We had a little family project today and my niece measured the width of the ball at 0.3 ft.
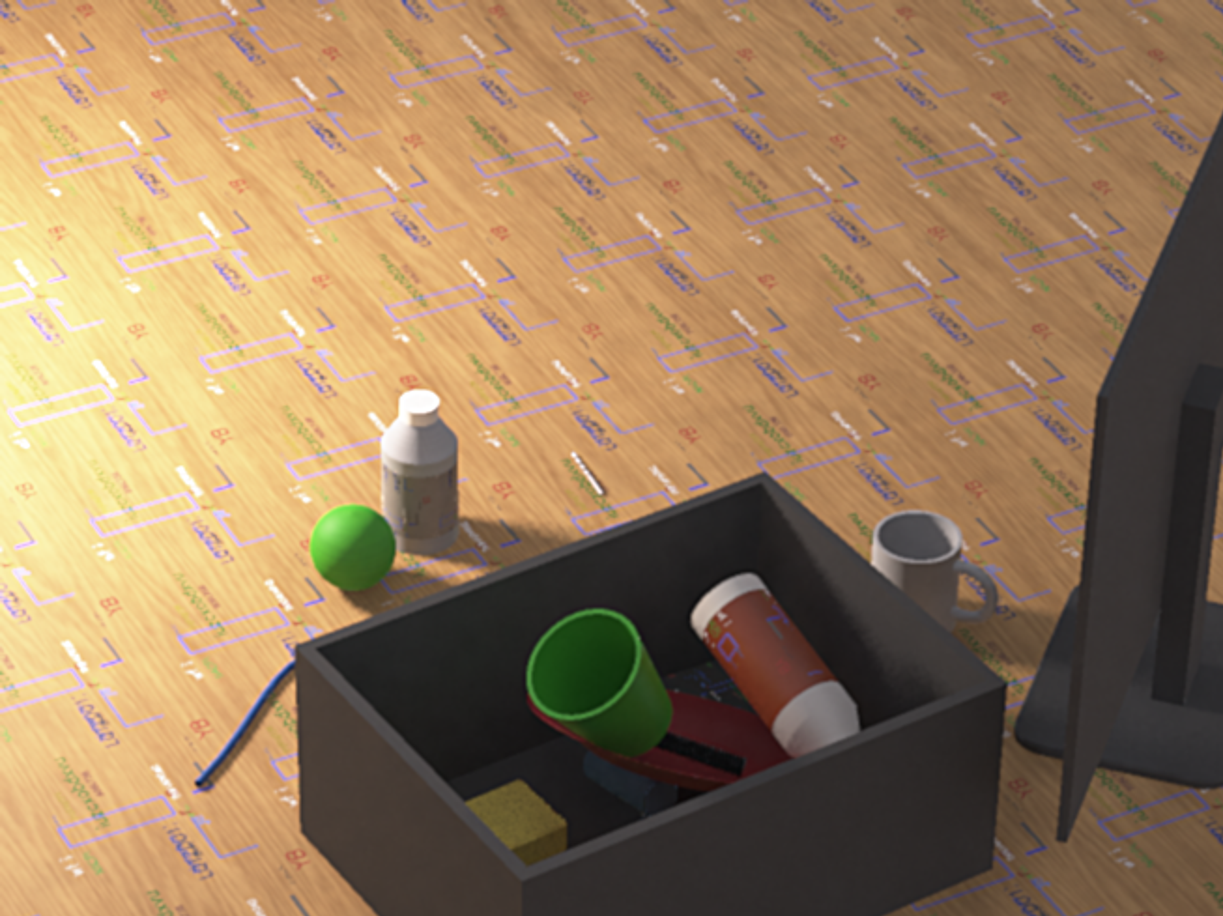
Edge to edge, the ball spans 0.3 ft.
